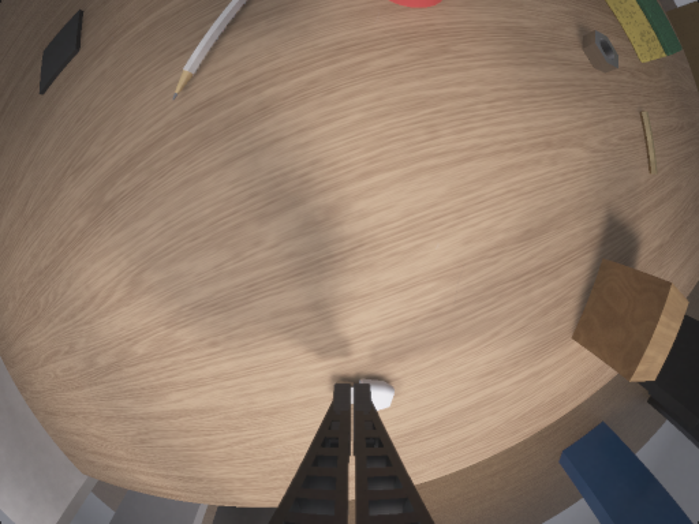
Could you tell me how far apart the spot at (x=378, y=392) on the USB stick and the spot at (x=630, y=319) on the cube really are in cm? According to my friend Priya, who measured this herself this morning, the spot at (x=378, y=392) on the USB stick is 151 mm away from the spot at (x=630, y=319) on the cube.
15.1 centimeters

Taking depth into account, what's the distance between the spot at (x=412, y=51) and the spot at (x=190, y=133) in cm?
approx. 11 centimeters

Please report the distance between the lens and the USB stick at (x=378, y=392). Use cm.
approx. 12.5 centimeters

